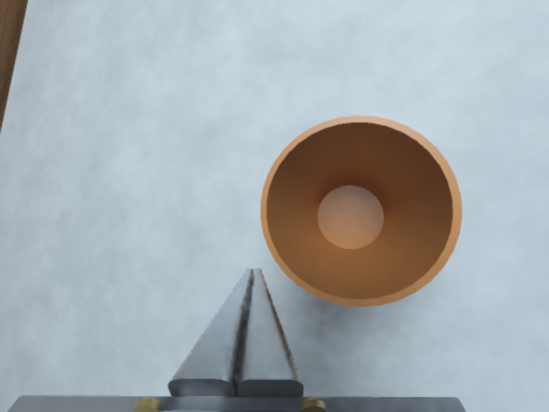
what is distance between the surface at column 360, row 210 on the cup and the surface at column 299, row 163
approx 90 millimeters
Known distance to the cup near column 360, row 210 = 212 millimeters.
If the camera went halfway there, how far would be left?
That comes to 106 millimeters.
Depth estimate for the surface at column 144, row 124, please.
296 millimeters.
